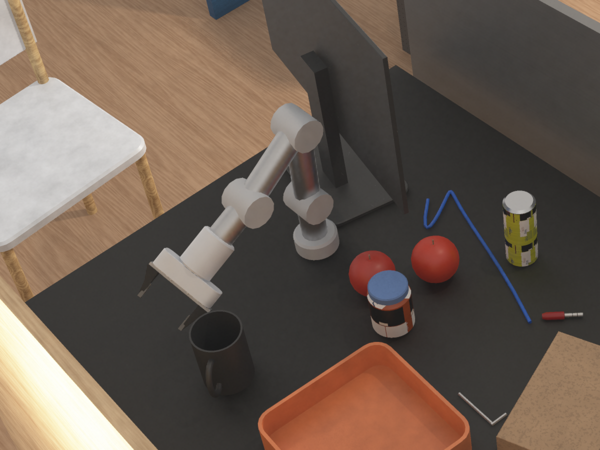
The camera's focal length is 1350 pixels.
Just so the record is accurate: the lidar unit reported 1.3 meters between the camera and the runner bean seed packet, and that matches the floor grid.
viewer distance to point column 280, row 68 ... 3.94 meters
